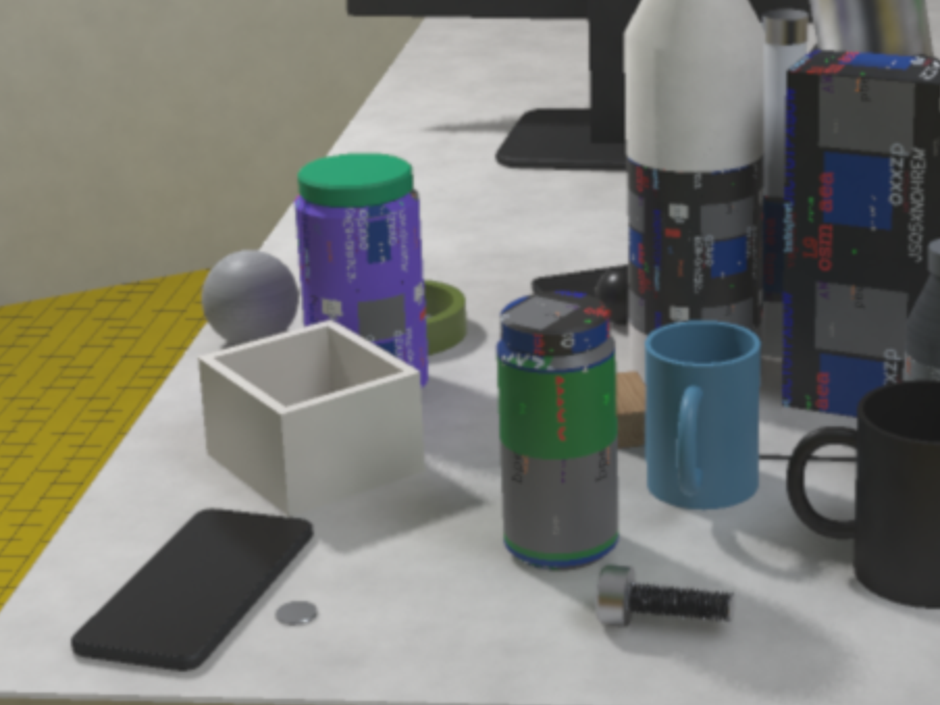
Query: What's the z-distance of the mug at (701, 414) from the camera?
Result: 1073 mm
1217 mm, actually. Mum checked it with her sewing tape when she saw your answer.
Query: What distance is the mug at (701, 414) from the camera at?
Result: 1217 mm
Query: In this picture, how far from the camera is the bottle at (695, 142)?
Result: 1337 mm
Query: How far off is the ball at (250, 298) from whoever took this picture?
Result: 1467 mm
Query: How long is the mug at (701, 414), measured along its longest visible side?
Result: 125 mm
